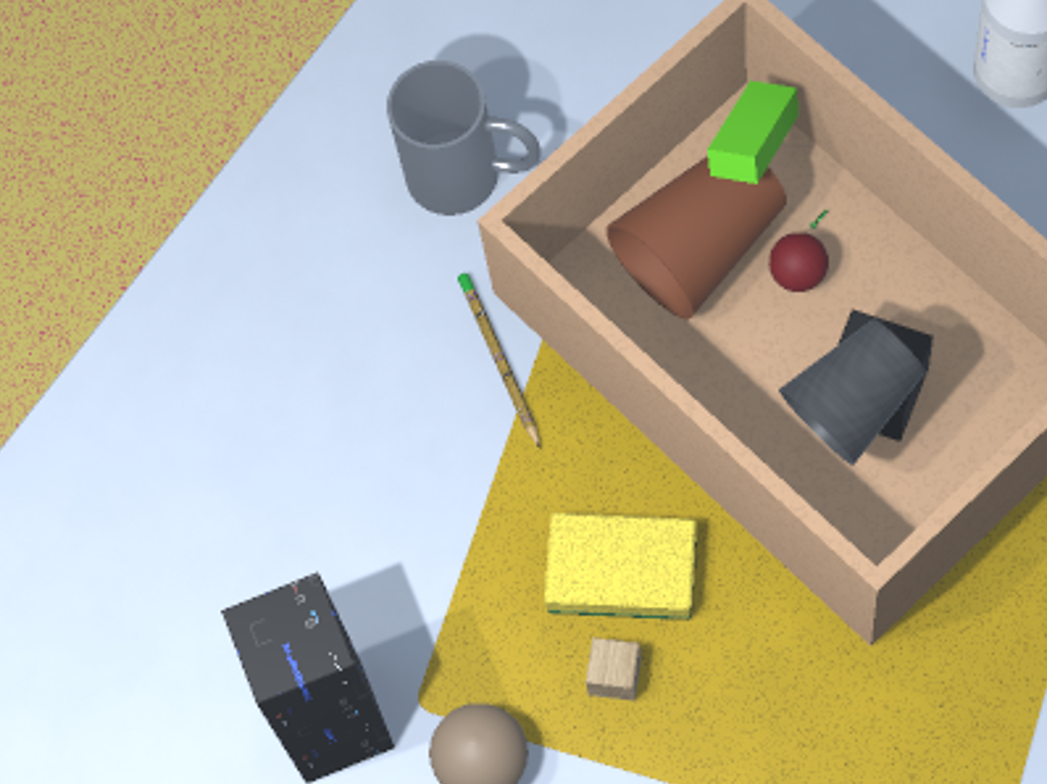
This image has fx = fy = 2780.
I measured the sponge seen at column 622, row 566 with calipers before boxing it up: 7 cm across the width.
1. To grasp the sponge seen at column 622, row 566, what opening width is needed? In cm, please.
7 cm.
